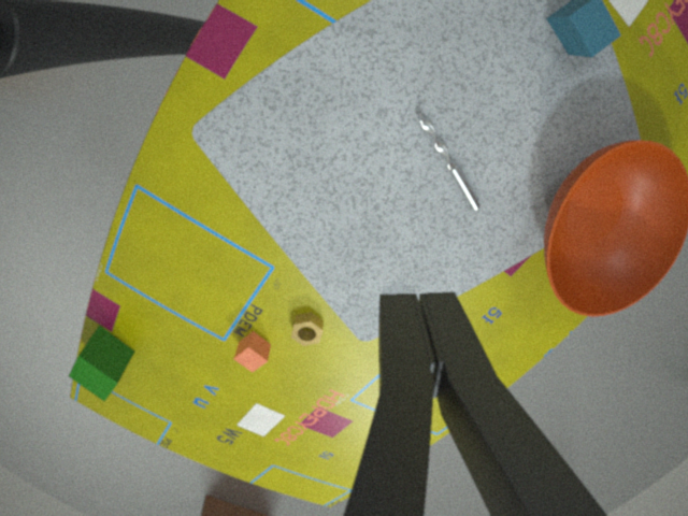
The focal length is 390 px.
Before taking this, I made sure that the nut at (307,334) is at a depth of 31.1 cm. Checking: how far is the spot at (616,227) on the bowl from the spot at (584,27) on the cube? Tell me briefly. It comes to 16.9 cm.
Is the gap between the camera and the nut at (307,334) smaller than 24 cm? No.
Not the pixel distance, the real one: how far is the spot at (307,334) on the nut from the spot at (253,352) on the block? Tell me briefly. I get 4.7 cm.
